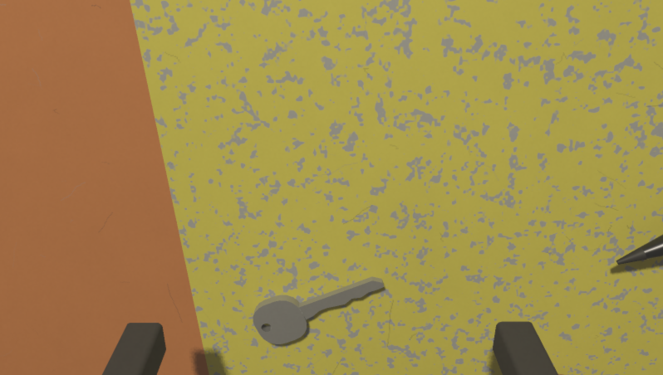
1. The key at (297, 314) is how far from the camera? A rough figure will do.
0.22 m
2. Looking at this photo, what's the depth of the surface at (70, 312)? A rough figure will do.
0.22 m
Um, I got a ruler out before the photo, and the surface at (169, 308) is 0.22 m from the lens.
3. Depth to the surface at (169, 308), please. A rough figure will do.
0.22 m
